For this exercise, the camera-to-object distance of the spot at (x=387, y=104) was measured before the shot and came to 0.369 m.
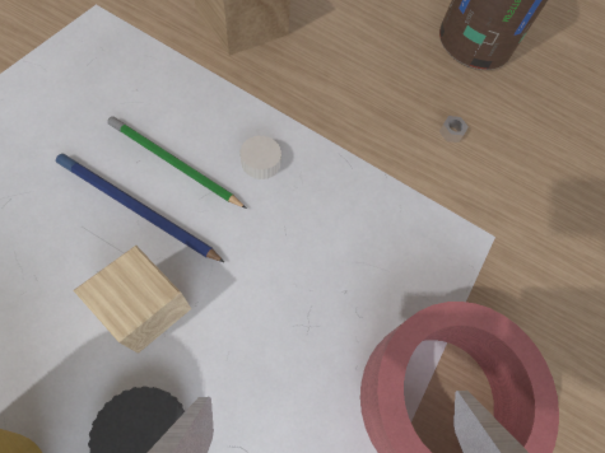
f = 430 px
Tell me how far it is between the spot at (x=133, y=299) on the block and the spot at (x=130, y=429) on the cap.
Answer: 0.07 m
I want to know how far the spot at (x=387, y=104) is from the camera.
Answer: Using the given value, 0.369 m.
